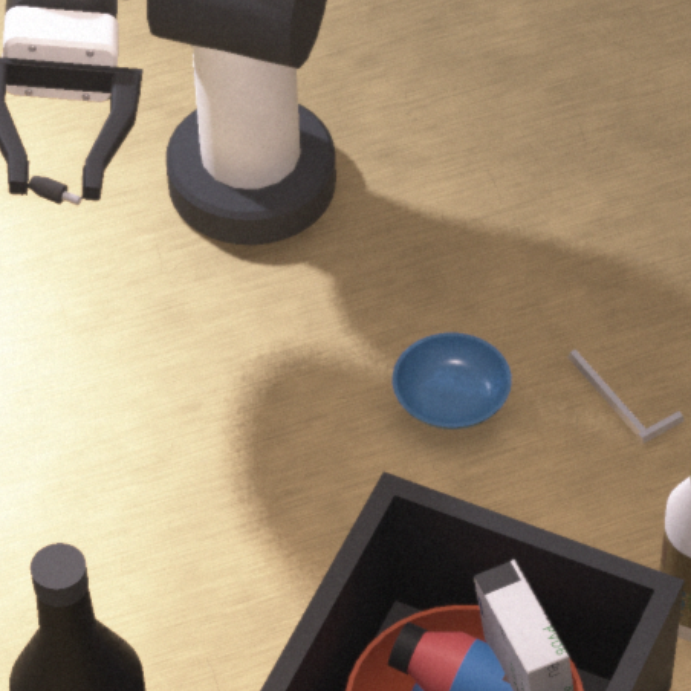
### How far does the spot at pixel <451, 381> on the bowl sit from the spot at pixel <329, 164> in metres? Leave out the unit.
0.19

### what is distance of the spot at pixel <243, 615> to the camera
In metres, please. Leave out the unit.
2.04

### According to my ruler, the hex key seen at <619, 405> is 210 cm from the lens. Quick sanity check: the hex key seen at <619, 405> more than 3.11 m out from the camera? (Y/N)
N

